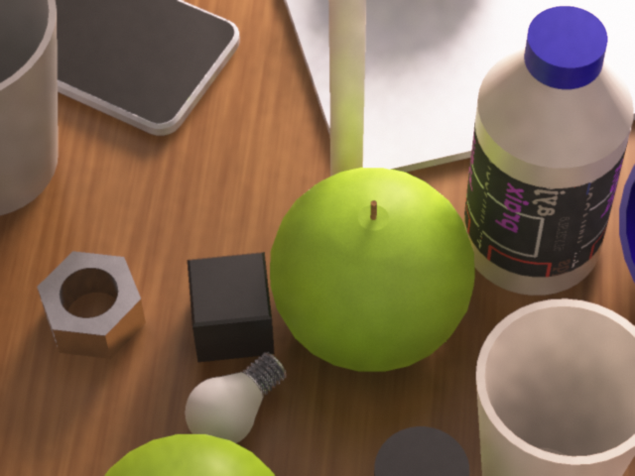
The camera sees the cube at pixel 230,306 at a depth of 672 mm.
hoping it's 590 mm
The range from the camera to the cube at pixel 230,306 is 672 mm.
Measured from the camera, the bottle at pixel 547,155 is 629 mm away.
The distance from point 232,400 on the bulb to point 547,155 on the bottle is 157 mm.
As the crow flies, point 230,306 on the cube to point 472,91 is 171 mm.
